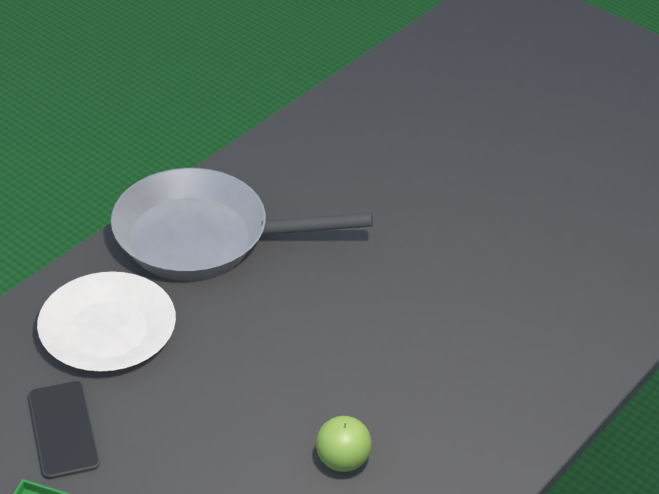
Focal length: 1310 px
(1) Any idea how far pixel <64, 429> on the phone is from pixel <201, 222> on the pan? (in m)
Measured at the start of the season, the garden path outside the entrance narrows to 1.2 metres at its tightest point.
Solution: 0.46
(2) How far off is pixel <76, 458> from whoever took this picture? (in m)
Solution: 1.75
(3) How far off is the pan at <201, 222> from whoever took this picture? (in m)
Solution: 2.1
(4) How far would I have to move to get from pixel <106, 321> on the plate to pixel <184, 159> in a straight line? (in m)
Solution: 1.67
